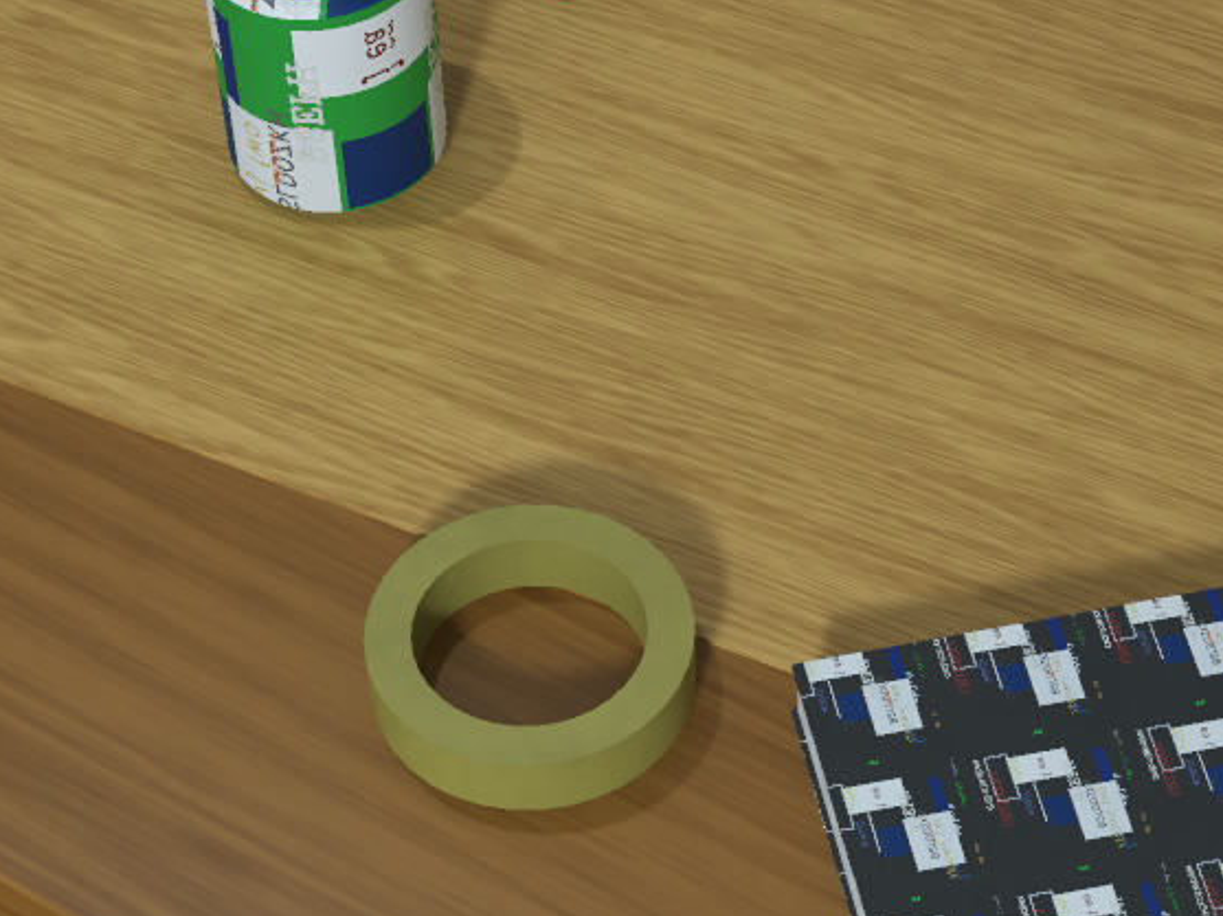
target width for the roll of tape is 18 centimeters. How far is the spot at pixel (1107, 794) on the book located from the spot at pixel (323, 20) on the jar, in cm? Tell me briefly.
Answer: About 37.8 cm, straight-line.
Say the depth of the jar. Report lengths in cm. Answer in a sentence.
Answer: That's 129.6 cm.
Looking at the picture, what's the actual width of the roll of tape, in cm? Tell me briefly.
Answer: Somewhere near 10.4 cm.
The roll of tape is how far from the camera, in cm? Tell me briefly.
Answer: 119 cm.
